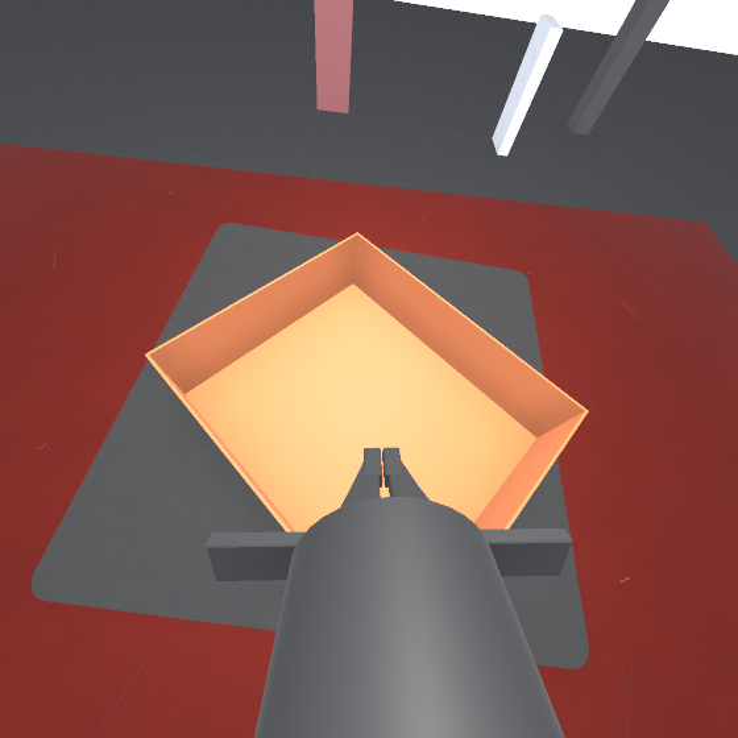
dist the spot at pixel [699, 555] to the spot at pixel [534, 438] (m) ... 0.16
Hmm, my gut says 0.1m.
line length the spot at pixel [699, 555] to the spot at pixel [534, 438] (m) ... 0.16
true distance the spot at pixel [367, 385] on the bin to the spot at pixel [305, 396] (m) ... 0.06
